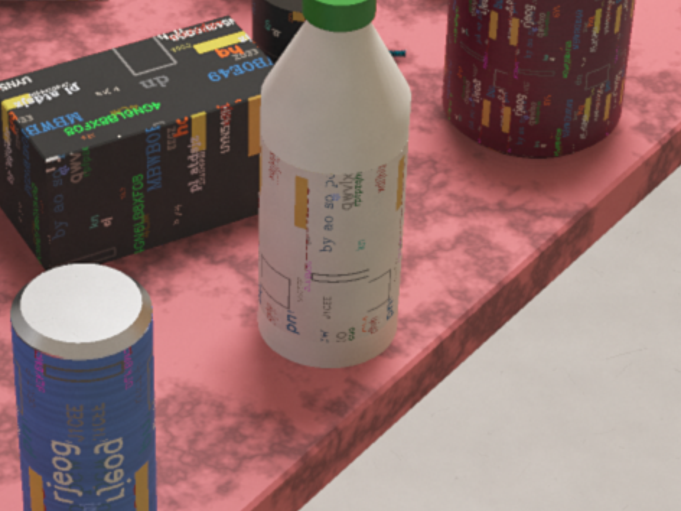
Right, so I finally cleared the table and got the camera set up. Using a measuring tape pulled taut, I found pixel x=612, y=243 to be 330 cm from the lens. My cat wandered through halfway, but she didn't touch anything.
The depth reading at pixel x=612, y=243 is 330 cm.
